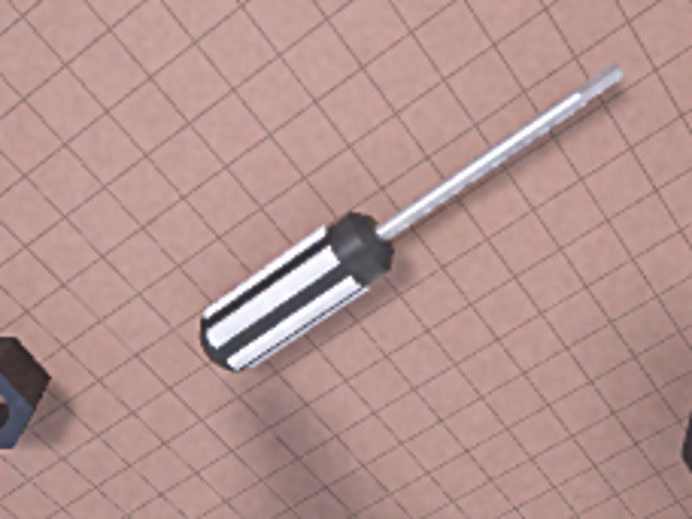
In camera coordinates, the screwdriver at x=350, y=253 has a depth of 16.6 centimetres.
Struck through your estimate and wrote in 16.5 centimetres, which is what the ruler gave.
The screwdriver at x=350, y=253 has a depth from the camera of 16.5 centimetres.
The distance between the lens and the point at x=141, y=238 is 18.1 centimetres.
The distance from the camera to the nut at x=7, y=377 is 18.4 centimetres.
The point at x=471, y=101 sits 16.6 centimetres from the camera.
